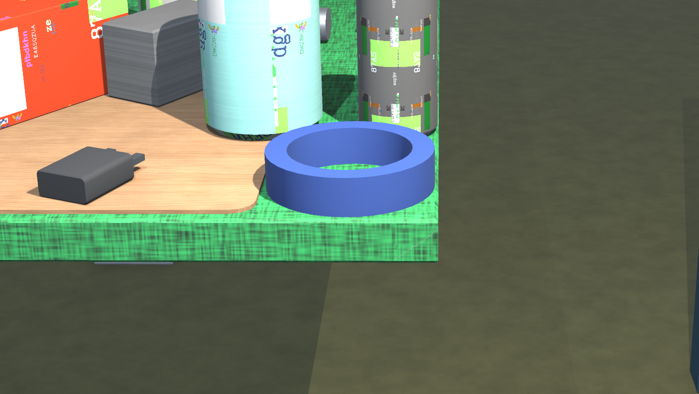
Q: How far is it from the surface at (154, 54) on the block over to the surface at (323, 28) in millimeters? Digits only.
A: 201
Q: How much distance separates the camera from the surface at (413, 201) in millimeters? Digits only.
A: 814
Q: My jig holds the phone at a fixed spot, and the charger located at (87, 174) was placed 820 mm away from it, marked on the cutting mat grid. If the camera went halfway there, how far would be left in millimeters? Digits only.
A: 410
